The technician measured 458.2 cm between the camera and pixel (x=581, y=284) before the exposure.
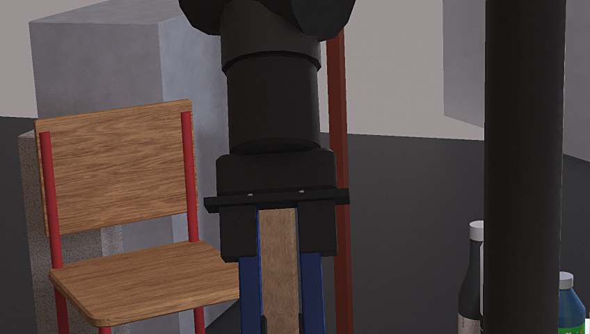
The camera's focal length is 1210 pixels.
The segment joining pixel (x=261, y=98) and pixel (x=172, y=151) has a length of 270.3 cm.
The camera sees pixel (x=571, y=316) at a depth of 170.8 cm.
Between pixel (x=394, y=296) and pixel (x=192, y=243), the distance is 117.5 cm.
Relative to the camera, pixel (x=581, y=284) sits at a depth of 458.2 cm.
